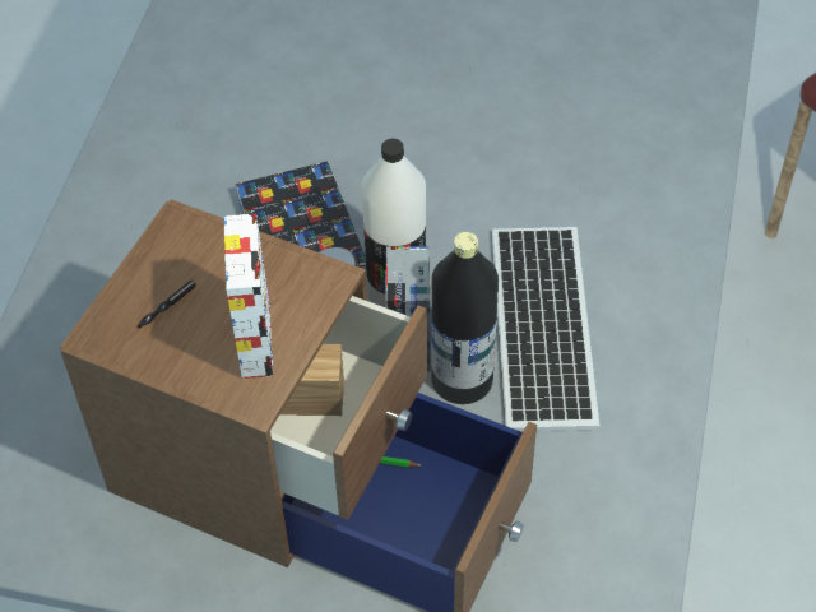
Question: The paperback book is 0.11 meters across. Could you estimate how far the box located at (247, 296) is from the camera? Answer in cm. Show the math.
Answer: True size ~ 4.4 cm
Endpoints: (229, 299), (267, 293)
Size in pixels = sqrt((267 - 229)**2 + (299 - 293)**2) = 38 px
Focal length ~ 1530 px
Depth = focal length * true size / size in pixels = 1530 * 4.4 / 38 = 177.2 cm
